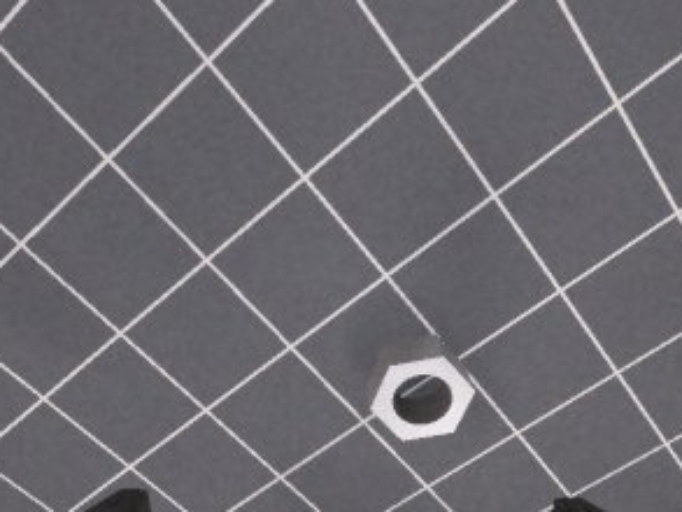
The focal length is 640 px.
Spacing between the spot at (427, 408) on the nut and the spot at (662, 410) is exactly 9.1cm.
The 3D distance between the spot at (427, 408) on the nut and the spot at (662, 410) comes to 9.1cm.
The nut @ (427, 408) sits 22.6cm from the camera.
